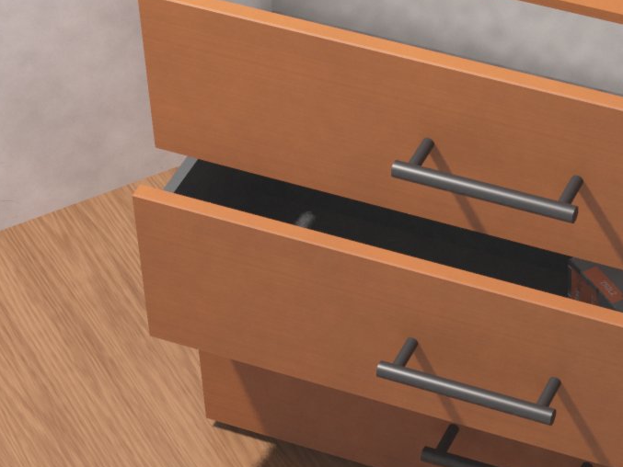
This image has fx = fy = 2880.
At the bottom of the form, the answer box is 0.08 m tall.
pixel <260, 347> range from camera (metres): 1.91
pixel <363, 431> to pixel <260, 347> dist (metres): 0.15
